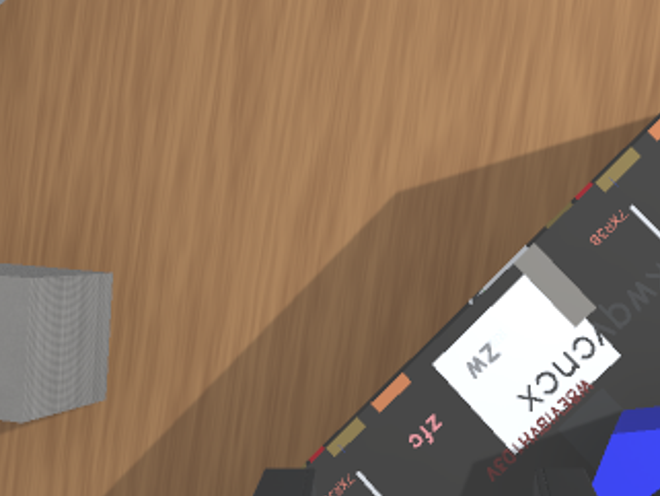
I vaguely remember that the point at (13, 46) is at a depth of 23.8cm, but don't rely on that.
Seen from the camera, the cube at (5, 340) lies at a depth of 24.7cm.
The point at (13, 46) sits 28.6cm from the camera.
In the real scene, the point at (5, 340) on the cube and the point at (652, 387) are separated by 15.7cm, point to point.
